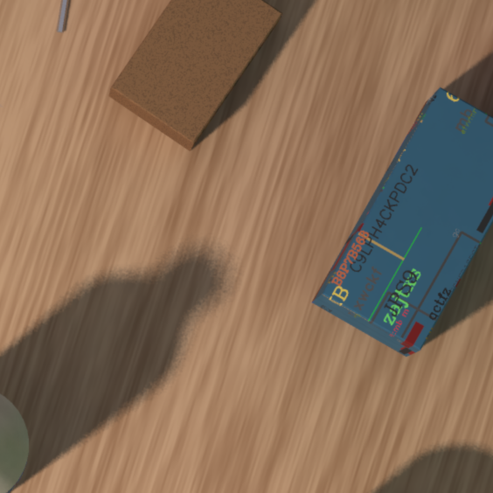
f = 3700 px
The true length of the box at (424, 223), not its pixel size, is 14 cm.
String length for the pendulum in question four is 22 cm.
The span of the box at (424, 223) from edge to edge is 7 cm.
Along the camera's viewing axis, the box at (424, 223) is 206 cm out.
